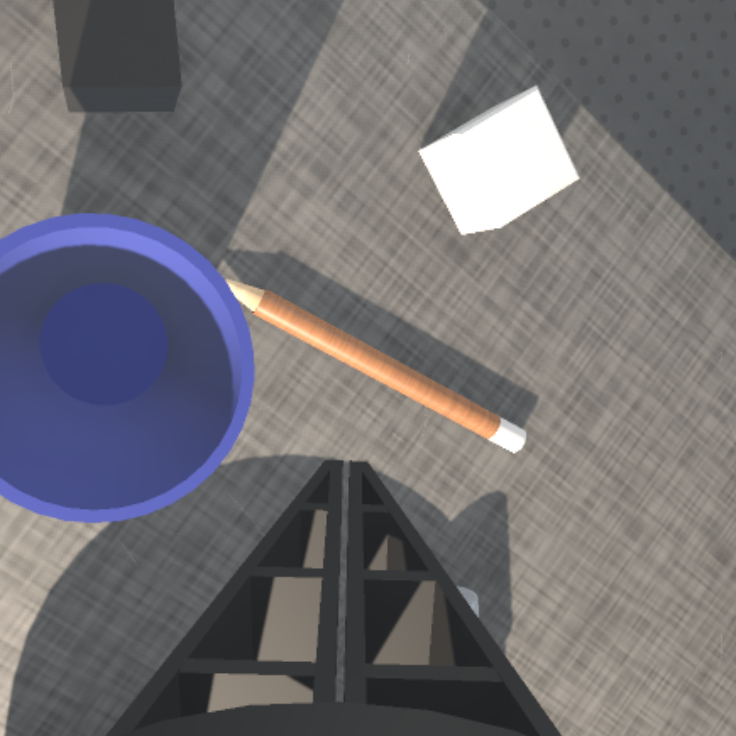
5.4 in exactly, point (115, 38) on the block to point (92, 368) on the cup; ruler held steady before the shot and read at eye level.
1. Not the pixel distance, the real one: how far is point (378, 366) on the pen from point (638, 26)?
Roughly 55.2 in.
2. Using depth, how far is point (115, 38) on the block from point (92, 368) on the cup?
5.4 in.
